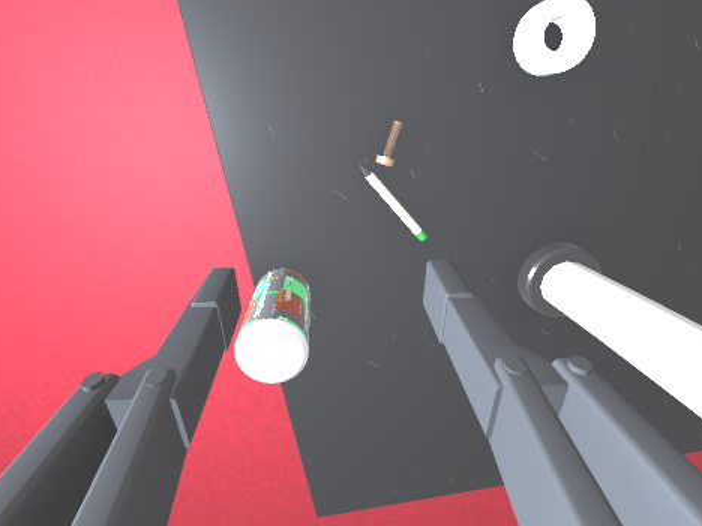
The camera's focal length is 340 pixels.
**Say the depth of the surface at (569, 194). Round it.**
0.41 meters

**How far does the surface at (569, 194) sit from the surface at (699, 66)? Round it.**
0.18 meters

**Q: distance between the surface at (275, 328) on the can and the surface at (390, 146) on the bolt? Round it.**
0.22 meters

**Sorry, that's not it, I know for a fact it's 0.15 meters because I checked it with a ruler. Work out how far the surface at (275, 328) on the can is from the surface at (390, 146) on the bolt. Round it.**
0.15 meters

